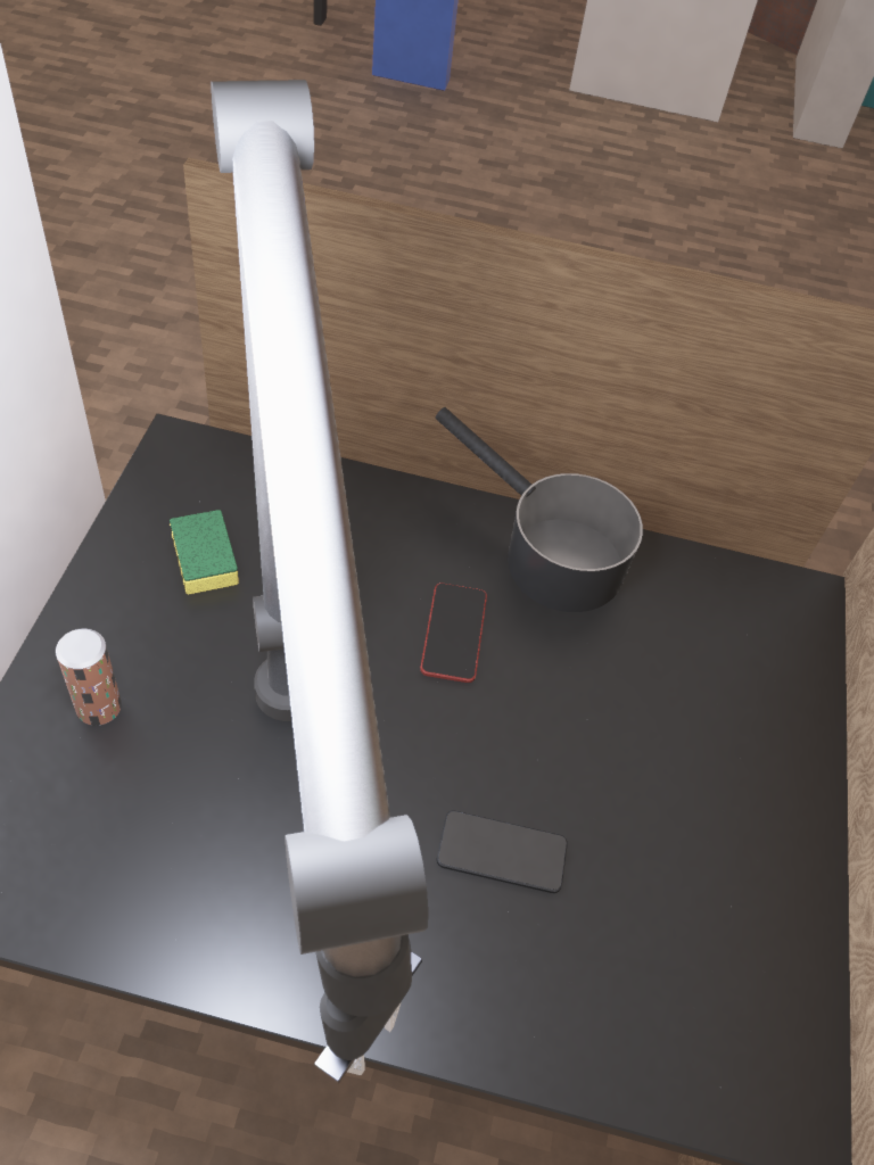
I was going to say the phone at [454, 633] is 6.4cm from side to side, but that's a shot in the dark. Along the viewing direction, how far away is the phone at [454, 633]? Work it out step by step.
True size ~ 7.0 cm
Edges: (428, 628), (481, 637)
Apparent size = sqrt((481 - 428)**2 + (637 - 628)**2) = 54 px
Focal length ~ 1060 px
Distance from the camera = focal length * true size / apparent size = 1060 * 7.0 / 54 = 137.4 cm
